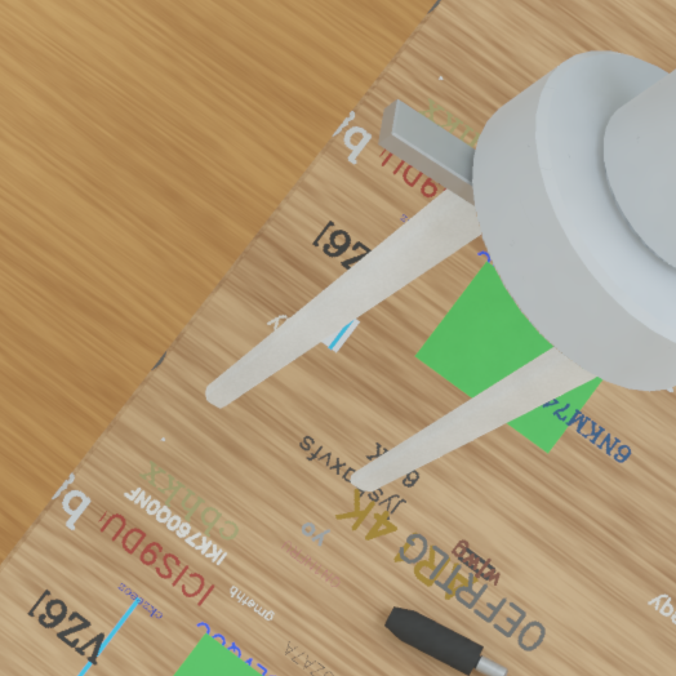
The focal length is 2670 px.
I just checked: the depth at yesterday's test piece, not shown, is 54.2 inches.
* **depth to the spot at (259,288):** 36.8 inches.
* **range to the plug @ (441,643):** 35.4 inches.
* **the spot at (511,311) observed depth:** 36.7 inches.
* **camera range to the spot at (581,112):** 24.7 inches.
